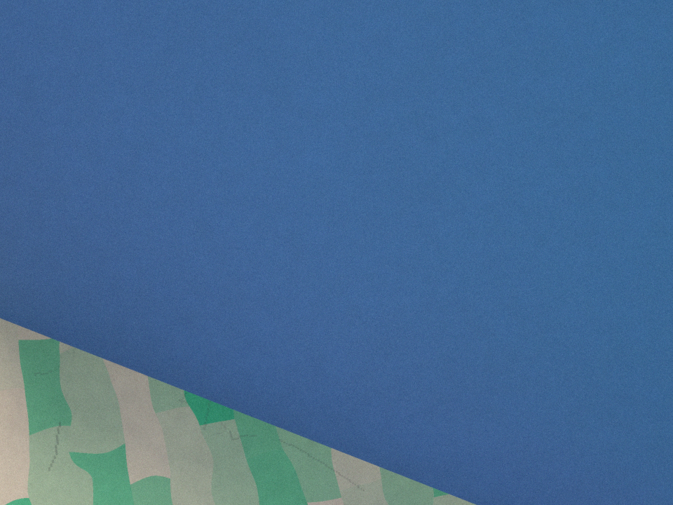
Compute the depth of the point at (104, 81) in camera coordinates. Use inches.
12

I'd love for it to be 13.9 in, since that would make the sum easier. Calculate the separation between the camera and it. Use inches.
12

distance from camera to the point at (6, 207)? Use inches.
14.2

